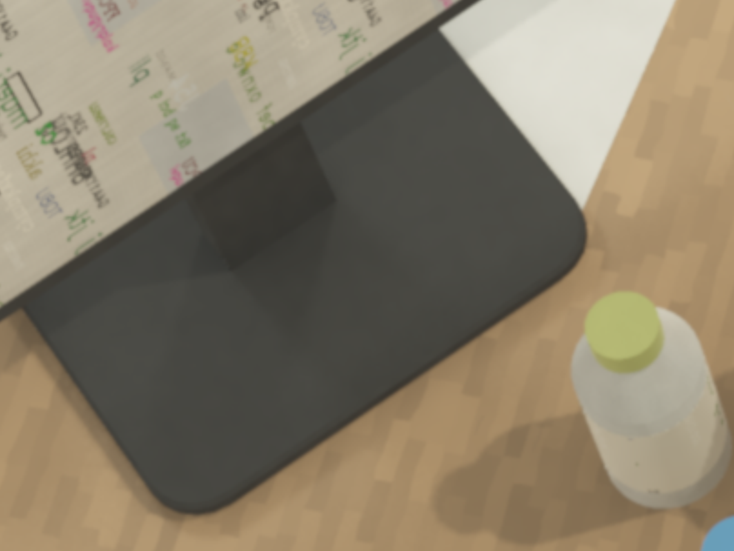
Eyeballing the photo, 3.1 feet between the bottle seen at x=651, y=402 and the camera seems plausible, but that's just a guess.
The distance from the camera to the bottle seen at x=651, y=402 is 6.2 feet.
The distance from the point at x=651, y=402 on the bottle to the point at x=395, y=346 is 0.5 feet.
